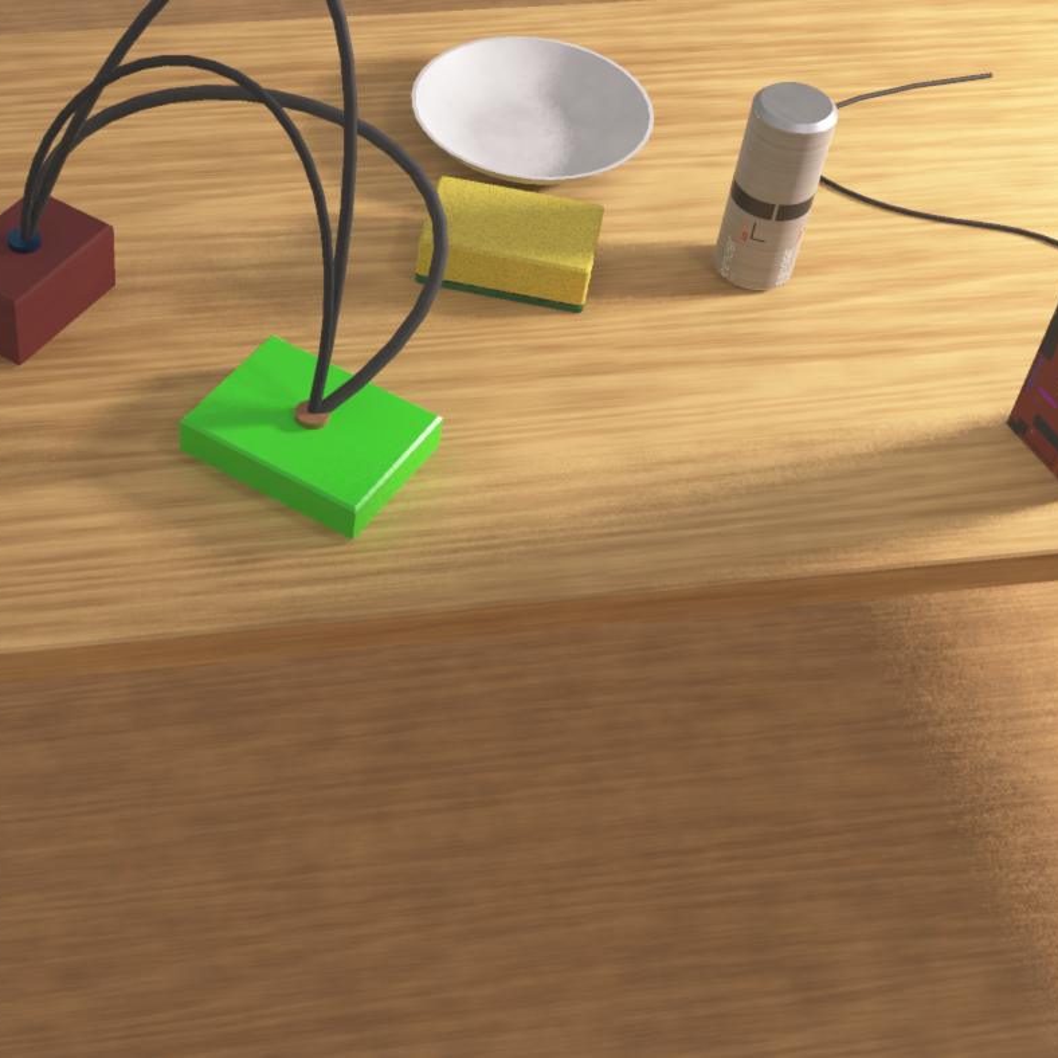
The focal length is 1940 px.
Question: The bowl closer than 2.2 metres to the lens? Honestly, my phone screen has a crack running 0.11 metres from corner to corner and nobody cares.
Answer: yes

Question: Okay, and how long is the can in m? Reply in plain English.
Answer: I make the can about 0.14 metres.

